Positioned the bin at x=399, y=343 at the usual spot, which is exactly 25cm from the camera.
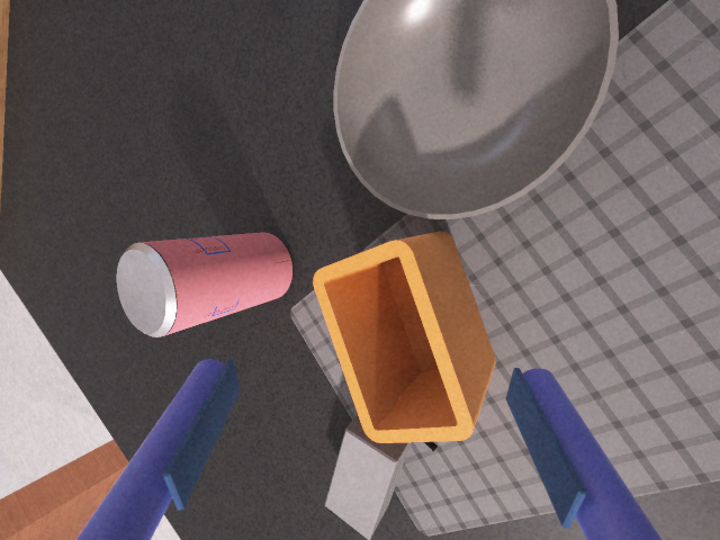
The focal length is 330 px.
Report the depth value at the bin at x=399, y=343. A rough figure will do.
25cm
